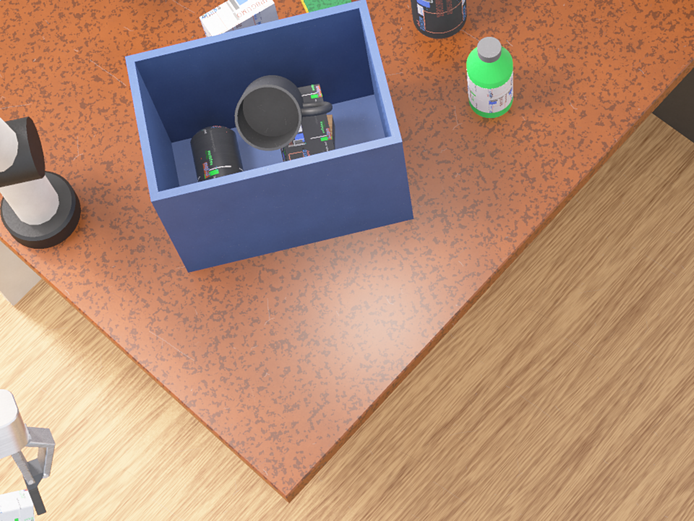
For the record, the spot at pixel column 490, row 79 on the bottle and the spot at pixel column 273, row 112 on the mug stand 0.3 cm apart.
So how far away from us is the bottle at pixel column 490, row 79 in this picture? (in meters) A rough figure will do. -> Approx. 1.9 m.
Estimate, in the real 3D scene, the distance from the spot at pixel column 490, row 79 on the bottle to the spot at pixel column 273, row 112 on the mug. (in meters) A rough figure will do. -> I think there's been a mix-up: it looks like 0.3 m, not 0.3 cm.
